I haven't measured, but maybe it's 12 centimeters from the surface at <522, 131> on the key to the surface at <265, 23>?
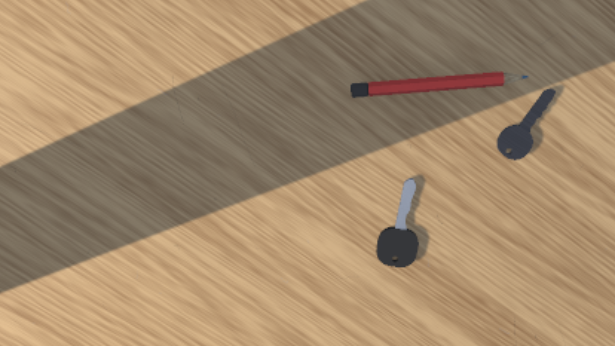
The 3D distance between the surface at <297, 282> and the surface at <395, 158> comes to 10.4 centimeters.
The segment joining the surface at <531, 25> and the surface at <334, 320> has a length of 22.1 centimeters.
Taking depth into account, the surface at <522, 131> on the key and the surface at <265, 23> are 16.5 centimeters apart.
